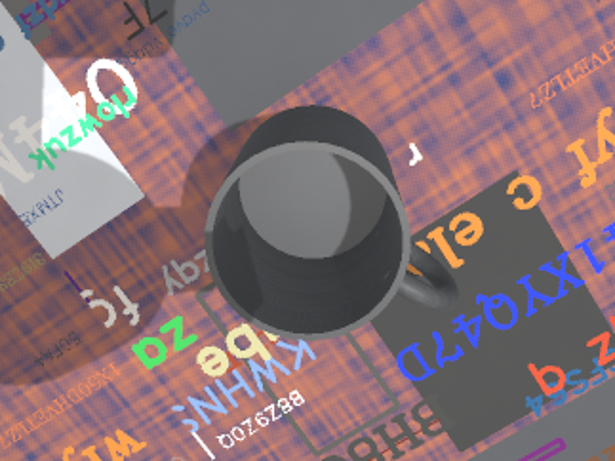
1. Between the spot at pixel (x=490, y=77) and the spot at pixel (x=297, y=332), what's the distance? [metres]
approximately 0.171 meters
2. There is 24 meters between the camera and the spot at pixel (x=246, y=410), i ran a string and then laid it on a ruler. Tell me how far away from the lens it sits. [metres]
Roughly 0.497 meters. The 24 meters figure must have the wrong number or unit.
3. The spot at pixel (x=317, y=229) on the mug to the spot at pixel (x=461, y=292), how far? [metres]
approximately 0.085 meters
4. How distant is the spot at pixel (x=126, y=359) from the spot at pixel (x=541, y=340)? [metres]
approximately 0.226 meters
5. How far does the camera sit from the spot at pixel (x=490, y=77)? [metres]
approximately 0.448 meters
